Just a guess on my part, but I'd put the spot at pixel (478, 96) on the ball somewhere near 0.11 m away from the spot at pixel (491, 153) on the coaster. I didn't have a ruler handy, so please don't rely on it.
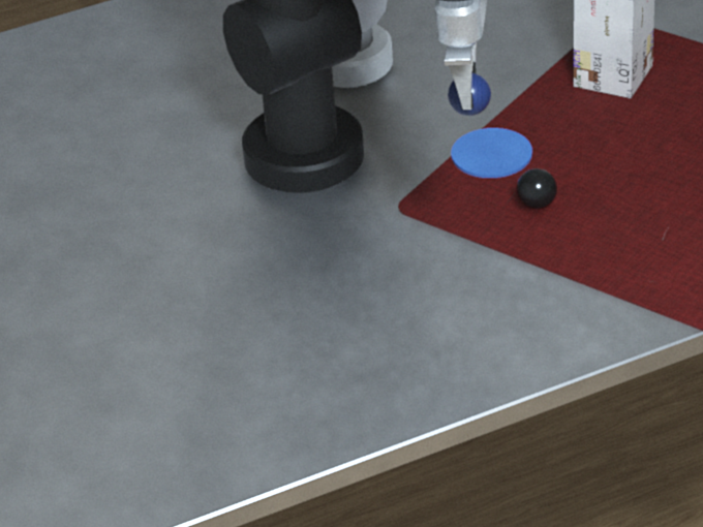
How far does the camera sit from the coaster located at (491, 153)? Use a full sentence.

The distance from the camera to the coaster located at (491, 153) is 2.24 m.

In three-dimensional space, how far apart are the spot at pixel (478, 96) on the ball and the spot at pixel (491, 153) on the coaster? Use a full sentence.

The spot at pixel (478, 96) on the ball and the spot at pixel (491, 153) on the coaster are 0.35 m apart.

